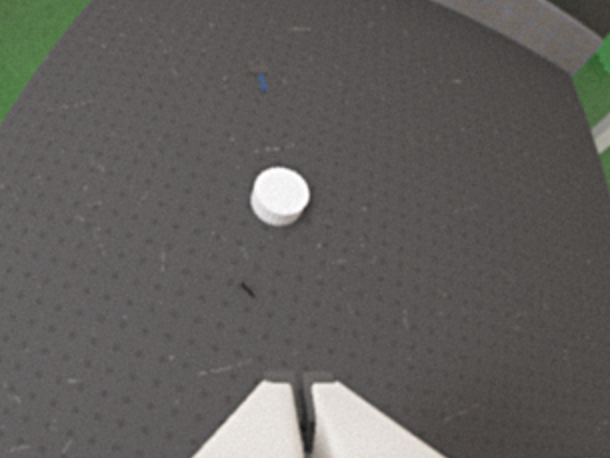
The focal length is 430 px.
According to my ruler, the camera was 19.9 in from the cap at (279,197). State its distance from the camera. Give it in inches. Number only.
19.9
